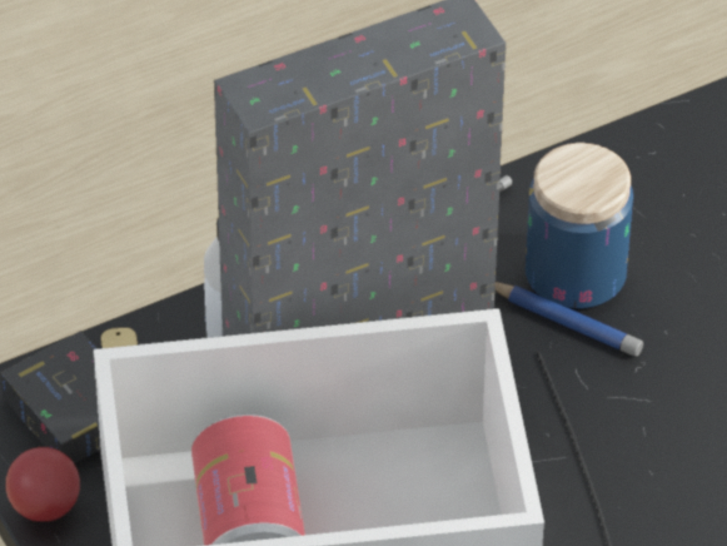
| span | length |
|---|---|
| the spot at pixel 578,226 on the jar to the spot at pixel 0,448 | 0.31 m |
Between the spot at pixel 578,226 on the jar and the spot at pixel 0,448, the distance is 0.31 m.
